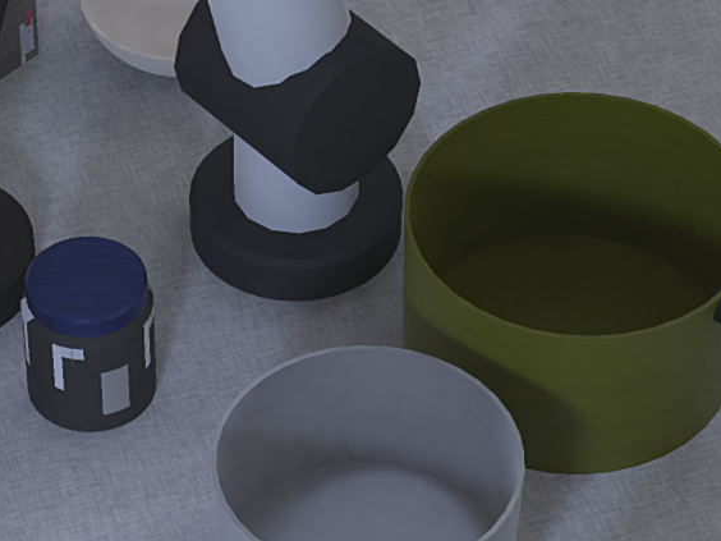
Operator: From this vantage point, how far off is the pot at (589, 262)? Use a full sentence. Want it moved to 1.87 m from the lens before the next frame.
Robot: The camera sees the pot at (589, 262) at a depth of 2.13 m.
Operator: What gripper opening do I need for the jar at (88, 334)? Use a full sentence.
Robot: The span of the jar at (88, 334) from edge to edge is 0.07 m.
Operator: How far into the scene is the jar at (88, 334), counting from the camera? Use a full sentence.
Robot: The camera sees the jar at (88, 334) at a depth of 2 m.
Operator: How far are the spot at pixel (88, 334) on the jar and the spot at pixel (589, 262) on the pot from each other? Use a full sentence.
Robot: In the real scene, the spot at pixel (88, 334) on the jar and the spot at pixel (589, 262) on the pot are separated by 0.33 m, point to point.
